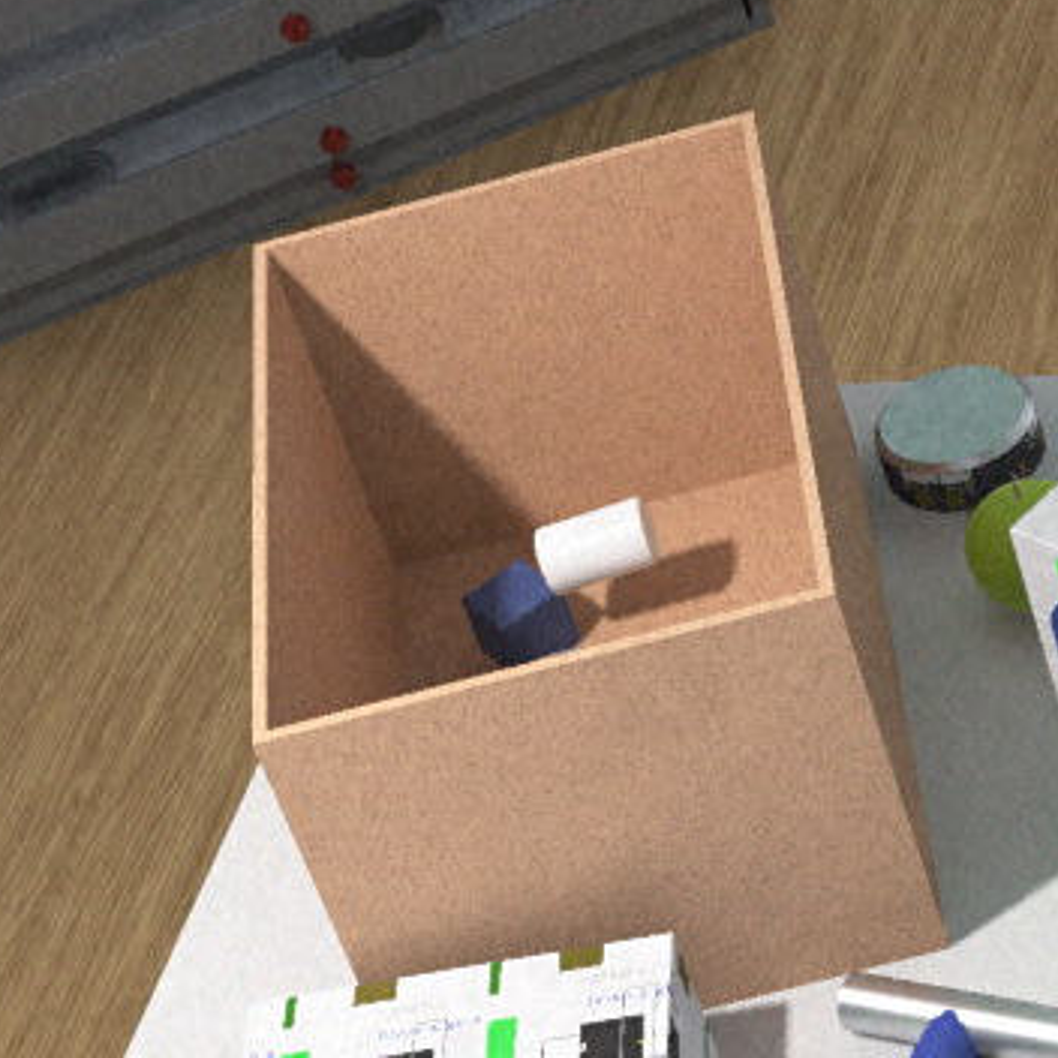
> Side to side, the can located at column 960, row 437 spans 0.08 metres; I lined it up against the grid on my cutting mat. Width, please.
0.08 metres
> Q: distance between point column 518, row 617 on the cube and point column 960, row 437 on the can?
approx. 0.24 metres
